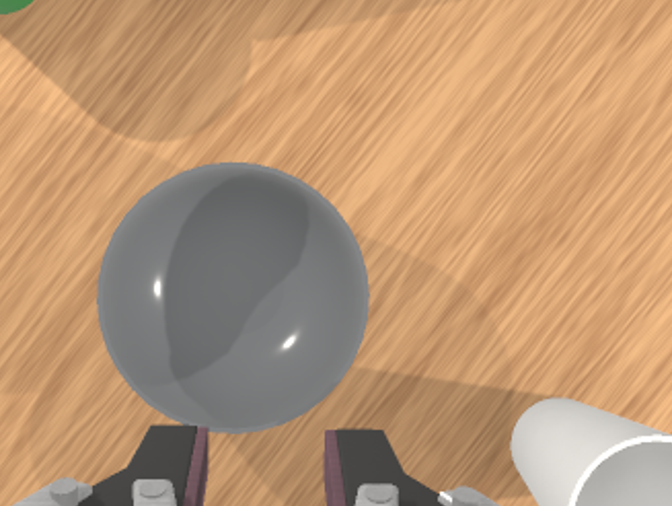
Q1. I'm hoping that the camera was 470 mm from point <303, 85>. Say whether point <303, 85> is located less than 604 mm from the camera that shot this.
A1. Yep.

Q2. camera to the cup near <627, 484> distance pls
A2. 460 mm.

